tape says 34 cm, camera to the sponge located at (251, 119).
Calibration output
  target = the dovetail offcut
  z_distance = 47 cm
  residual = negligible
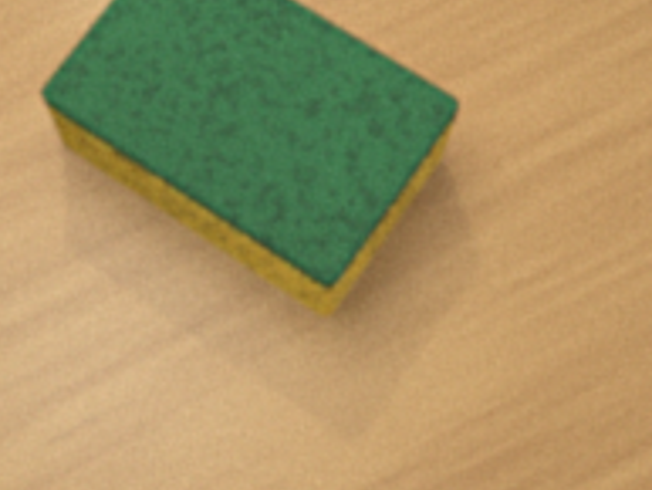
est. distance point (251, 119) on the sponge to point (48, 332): 8.7 cm
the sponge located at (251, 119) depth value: 34 cm
